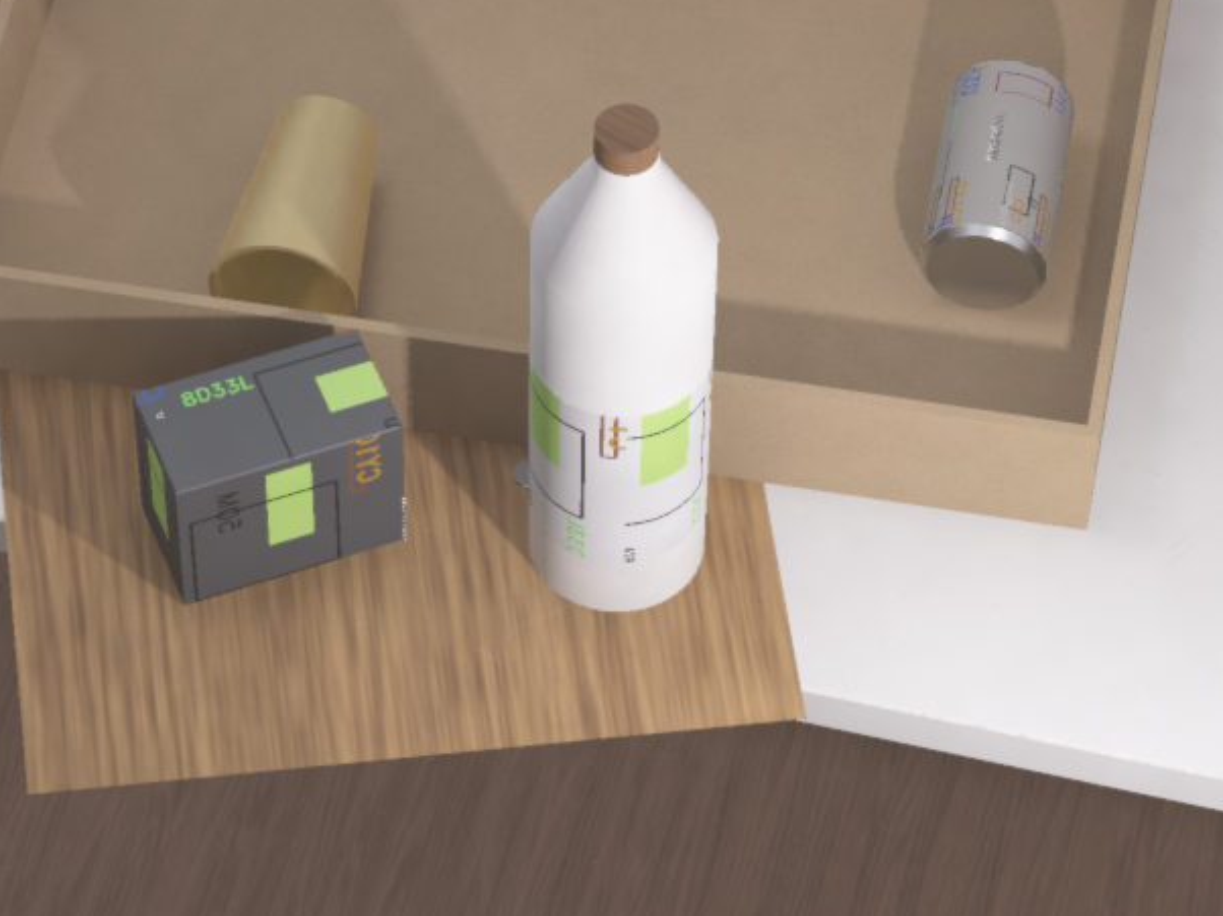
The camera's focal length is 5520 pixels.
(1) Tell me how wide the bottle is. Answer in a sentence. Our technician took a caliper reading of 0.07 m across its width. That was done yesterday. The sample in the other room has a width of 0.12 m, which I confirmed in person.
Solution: Measured across, the bottle comes to 0.07 m.
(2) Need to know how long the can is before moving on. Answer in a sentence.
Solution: The overall length of the can works out to 0.11 m.
